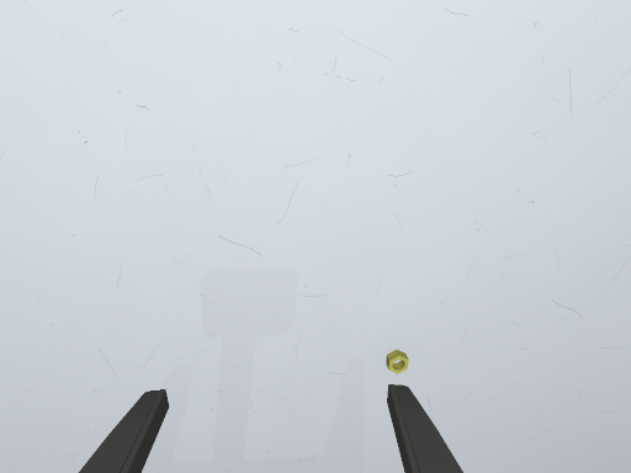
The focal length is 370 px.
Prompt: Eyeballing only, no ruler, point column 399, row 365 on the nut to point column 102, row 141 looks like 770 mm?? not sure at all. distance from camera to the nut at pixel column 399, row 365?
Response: The depth is 185 mm.

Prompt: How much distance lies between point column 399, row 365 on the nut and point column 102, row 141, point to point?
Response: They're about 164 mm apart.

